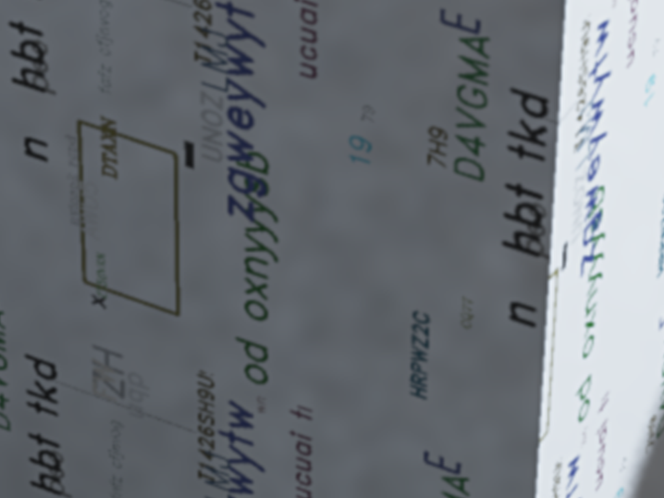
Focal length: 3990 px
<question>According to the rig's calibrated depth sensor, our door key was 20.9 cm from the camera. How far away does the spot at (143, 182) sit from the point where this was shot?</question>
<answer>approximately 49.9 cm</answer>
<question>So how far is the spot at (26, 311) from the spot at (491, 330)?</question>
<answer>approximately 7.1 cm</answer>
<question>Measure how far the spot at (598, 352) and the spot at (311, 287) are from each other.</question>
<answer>approximately 3.8 cm</answer>
